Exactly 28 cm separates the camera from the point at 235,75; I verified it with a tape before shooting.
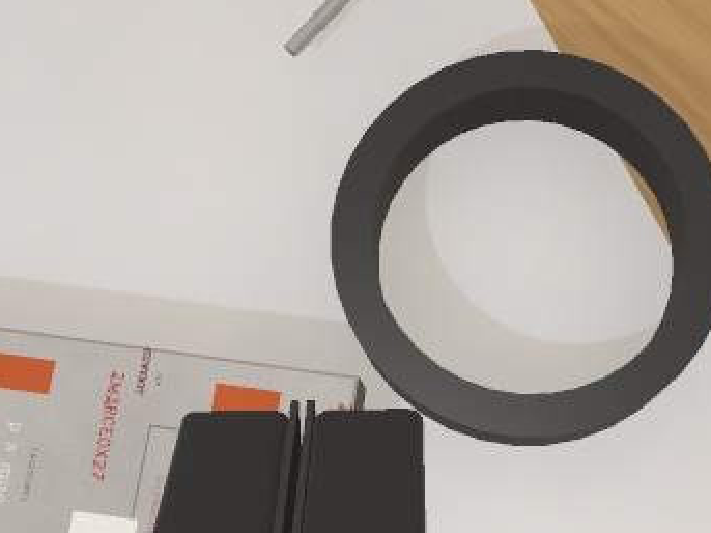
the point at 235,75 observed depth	28 cm.
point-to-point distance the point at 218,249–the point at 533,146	7 cm.
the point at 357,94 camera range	28 cm.
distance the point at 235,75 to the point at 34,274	6 cm.
